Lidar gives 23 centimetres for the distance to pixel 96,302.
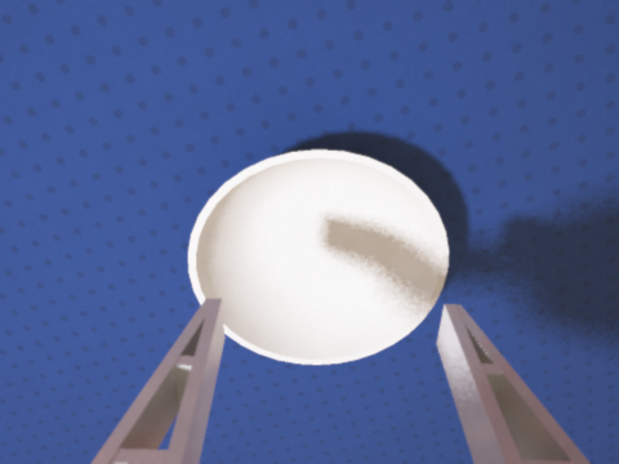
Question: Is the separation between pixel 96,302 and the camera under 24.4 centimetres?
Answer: Yep

